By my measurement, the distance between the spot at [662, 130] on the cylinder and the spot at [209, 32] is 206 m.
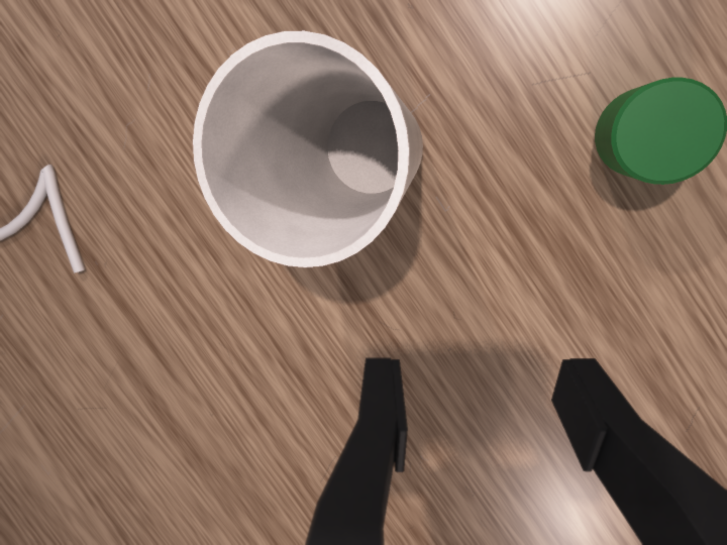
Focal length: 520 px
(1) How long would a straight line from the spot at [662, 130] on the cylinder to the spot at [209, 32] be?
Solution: About 206 mm, going by the photo. Is 206 m a typo?
